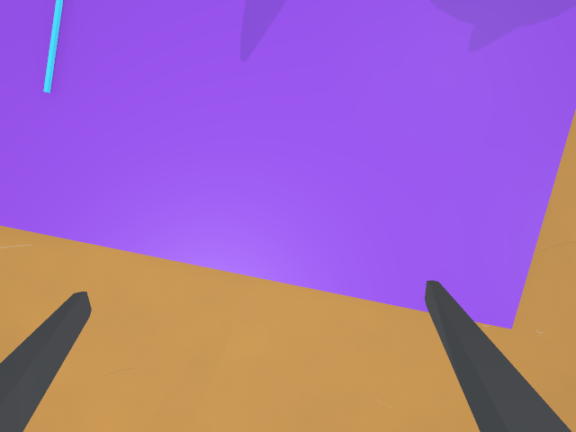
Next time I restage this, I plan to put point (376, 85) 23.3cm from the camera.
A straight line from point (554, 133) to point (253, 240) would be 16cm long.
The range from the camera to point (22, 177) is 23.3cm.
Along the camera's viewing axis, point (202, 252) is 23.8cm out.
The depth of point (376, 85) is 22.6cm.
